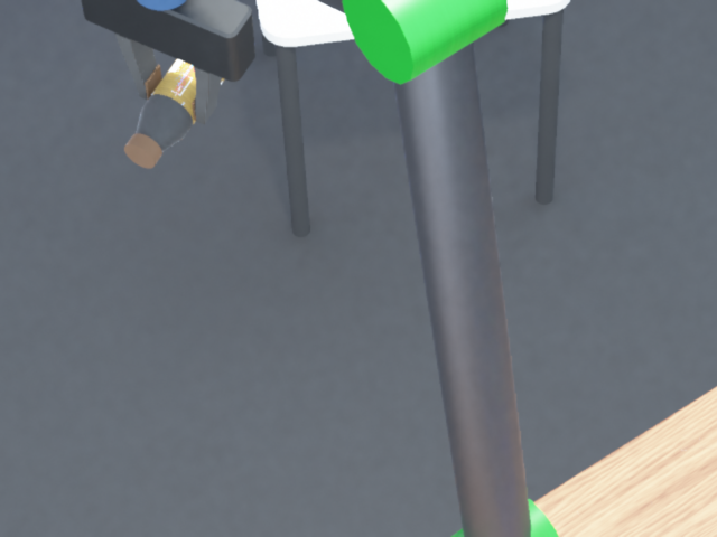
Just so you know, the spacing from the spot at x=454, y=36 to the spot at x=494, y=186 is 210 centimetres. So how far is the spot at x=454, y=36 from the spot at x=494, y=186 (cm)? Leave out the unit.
210
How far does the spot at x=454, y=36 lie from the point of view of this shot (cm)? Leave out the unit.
148
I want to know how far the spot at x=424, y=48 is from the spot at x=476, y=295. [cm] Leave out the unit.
26
